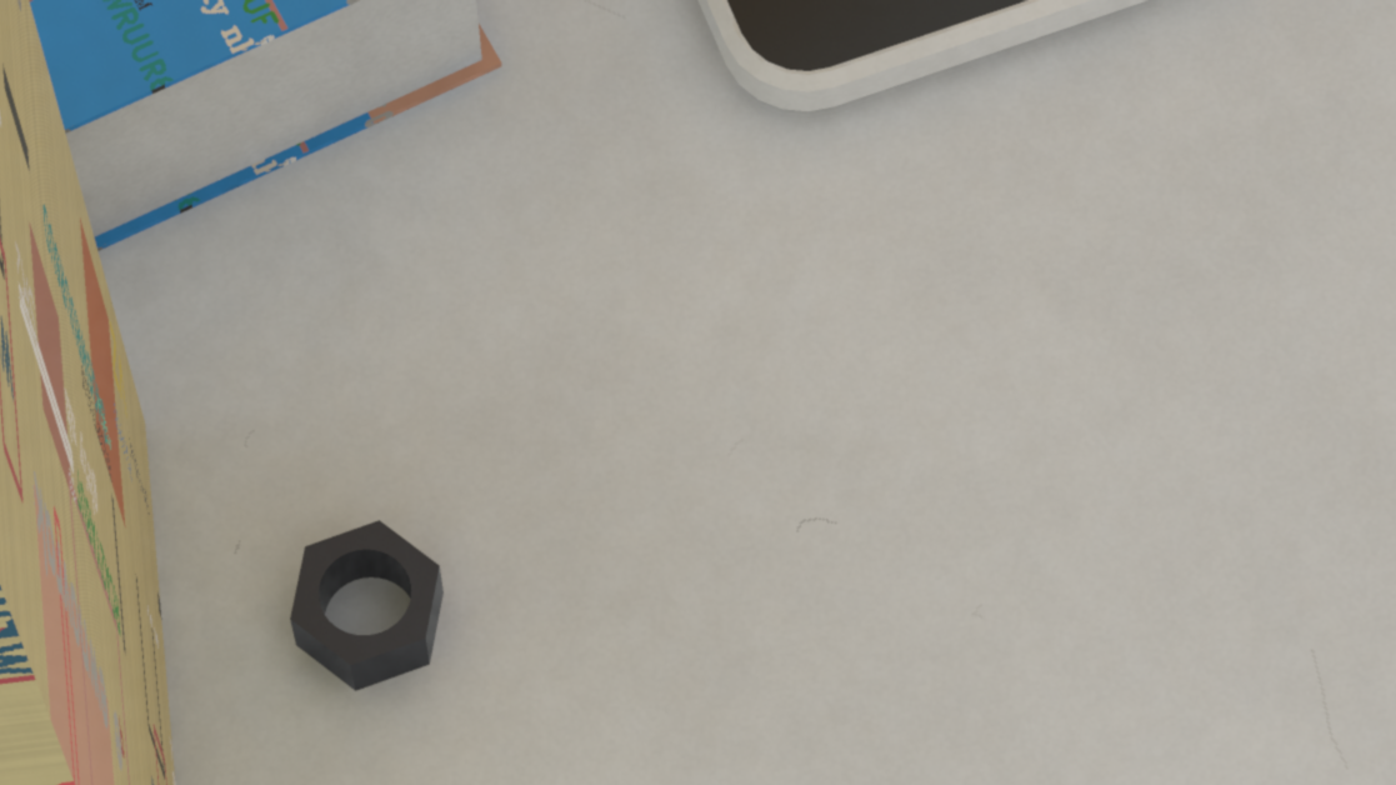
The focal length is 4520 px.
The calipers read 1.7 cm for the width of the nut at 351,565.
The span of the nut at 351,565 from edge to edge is 1.7 cm.
